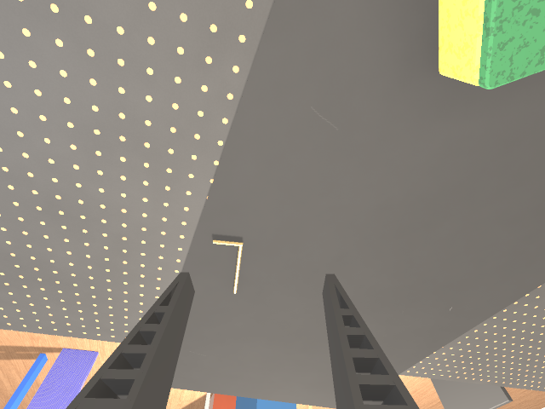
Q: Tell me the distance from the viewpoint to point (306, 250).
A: Approximately 224 mm
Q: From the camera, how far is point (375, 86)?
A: Approximately 148 mm
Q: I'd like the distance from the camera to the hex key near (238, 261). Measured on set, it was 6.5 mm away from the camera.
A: I think there's been a mix-up: it looks like 225 mm, not 6.5 mm.
